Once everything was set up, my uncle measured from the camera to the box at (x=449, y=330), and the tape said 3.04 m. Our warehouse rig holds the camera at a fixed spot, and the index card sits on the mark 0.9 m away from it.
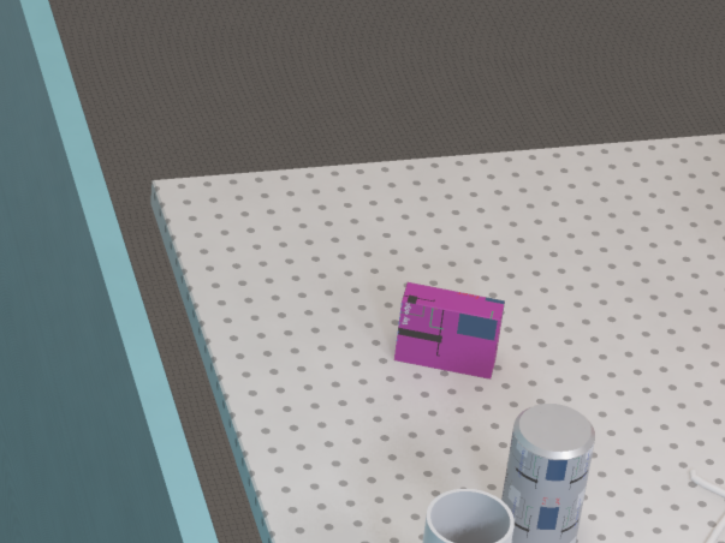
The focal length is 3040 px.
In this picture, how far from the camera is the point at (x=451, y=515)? ~2.76 m
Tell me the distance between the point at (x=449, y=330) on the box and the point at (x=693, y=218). ~0.4 m
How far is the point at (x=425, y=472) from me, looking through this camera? ~2.95 m
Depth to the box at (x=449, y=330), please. 3.04 m
